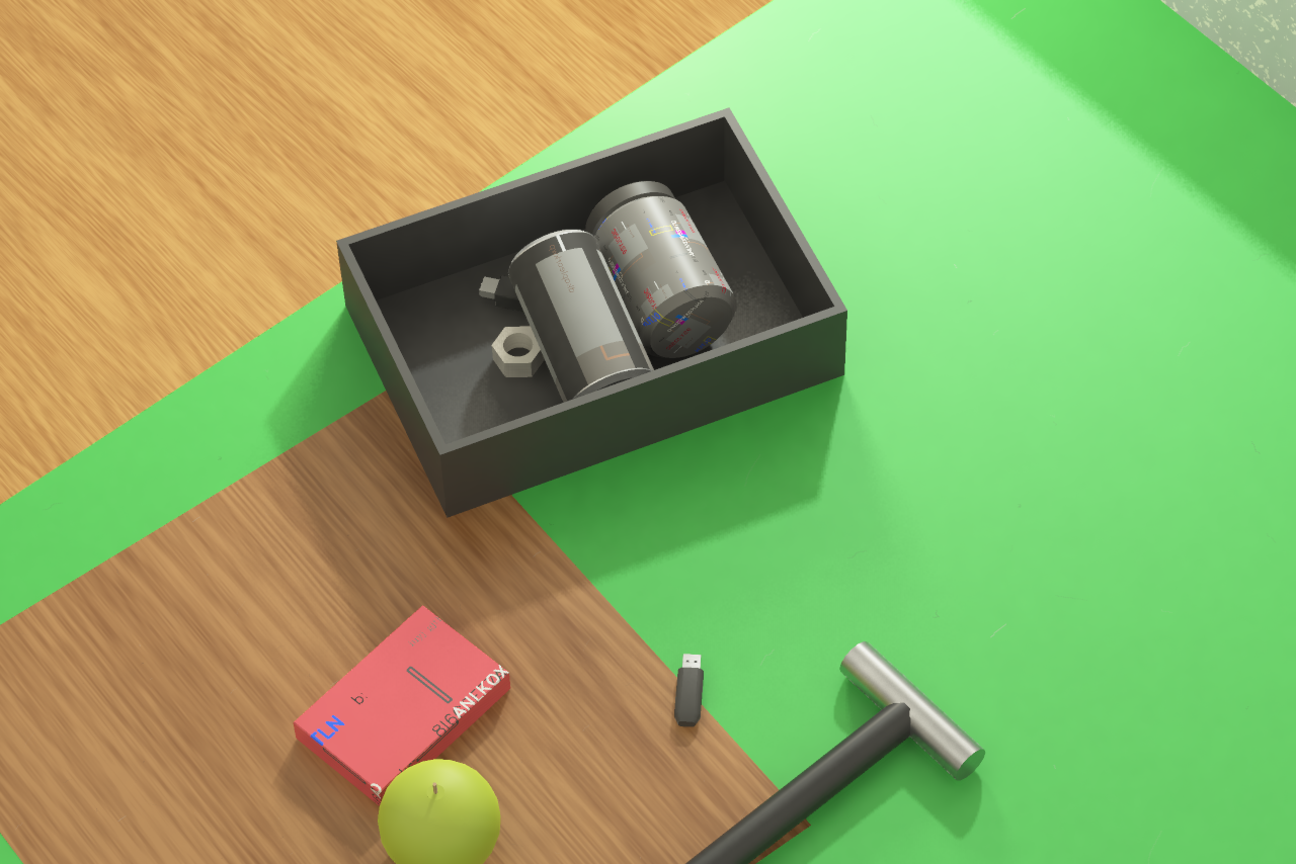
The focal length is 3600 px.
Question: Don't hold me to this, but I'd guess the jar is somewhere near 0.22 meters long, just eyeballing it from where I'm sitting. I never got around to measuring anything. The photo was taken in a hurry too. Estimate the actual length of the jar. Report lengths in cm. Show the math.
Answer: Depth ≈ 252.4 cm
Endpoints: (622, 187), (702, 348)
Span in the image = √((702 − 622)² + (348 − 187)²) = 180 px
Actual span = depth × span in the image ÷ focal length = 252.4 × 180 ÷ 3600 = 12.6 cm
